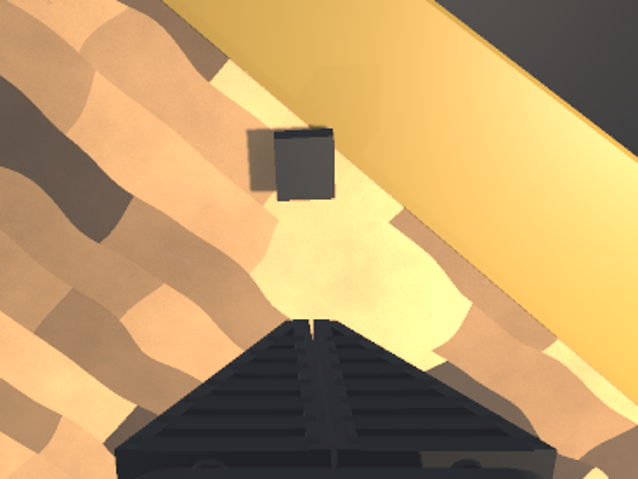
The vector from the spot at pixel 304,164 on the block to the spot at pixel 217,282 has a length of 0.08 meters.
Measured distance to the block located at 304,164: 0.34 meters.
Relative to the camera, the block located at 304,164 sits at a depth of 0.34 meters.
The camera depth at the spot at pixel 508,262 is 0.38 meters.
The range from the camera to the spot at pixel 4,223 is 0.36 meters.
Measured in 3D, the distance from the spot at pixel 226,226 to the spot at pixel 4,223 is 0.1 meters.
